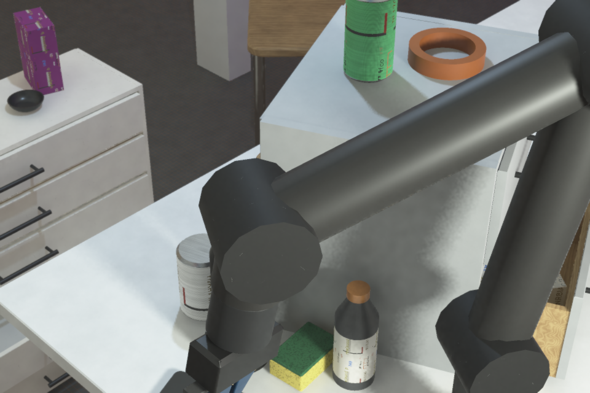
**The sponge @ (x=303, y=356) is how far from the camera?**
around 137.4cm

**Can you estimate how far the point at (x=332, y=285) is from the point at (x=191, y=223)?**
around 36.4cm

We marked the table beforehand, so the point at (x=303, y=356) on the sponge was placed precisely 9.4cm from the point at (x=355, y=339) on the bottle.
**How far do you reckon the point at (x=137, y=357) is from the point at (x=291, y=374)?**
around 22.3cm

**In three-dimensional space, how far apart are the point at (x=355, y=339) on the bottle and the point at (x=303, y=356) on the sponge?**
9.4cm

